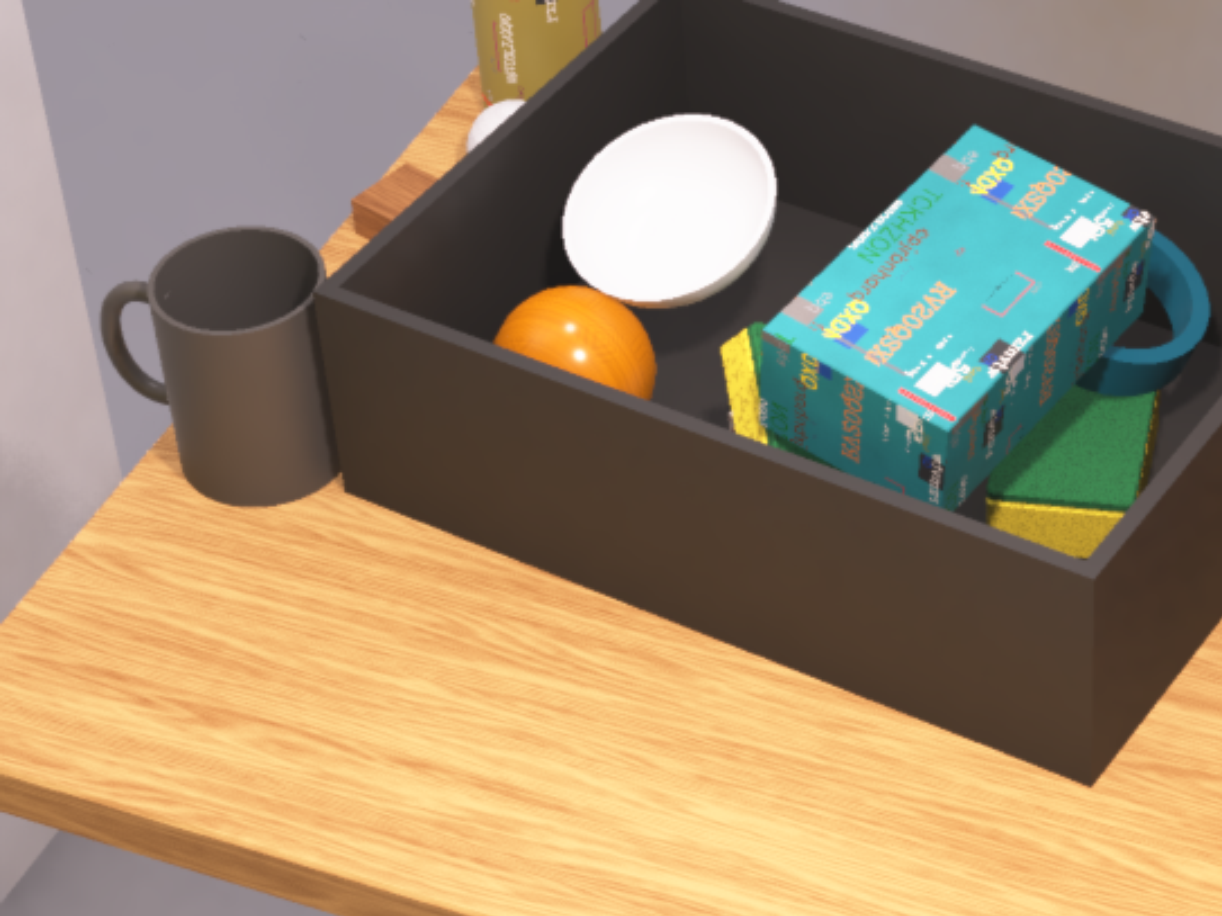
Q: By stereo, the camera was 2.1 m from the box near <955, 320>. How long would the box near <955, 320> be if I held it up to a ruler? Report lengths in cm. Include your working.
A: Depth = 210.0 cm (your figure)
Endpoints: (823, 457), (1083, 183)
Apparent size = √((1083 - 823)² + (457 - 183)²) = 378 px
Focal length ≈ 3780 px
True size = depth · apparent size / focal length = 210.0 · 378 / 3780 = 21.0 cm
